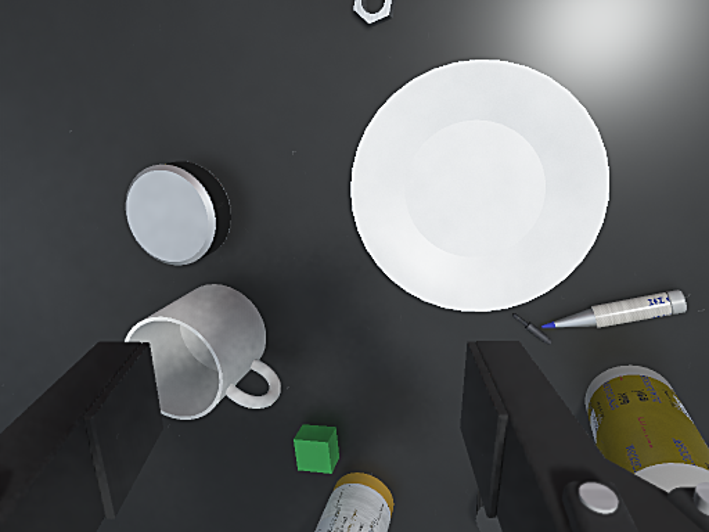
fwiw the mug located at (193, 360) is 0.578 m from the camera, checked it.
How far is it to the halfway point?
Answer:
0.289 m
